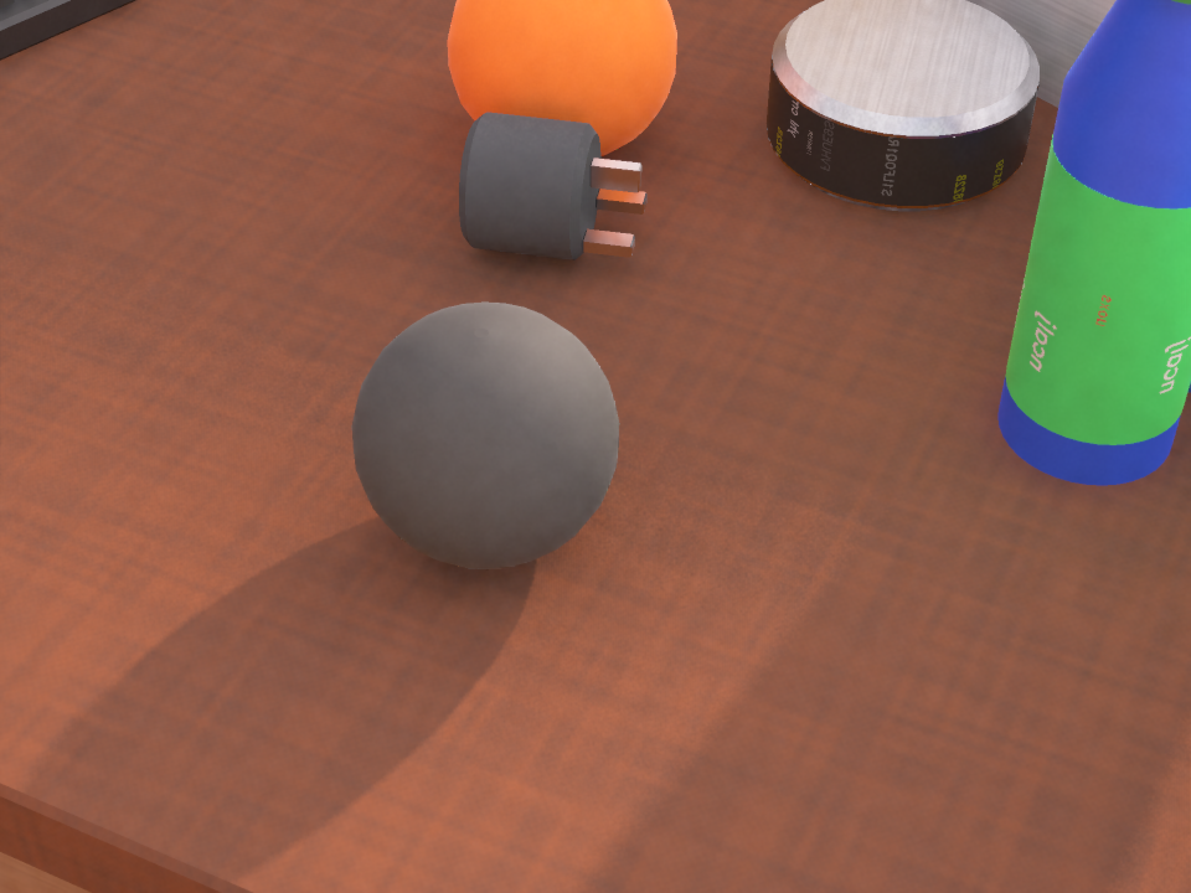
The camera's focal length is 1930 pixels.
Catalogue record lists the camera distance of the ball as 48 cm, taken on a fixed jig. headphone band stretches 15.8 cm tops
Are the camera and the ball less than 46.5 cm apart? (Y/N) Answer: N.
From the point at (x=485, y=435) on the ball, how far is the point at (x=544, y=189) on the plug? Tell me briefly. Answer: Straight line: 14.3 cm.
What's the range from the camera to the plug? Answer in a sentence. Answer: It's 60 cm away.
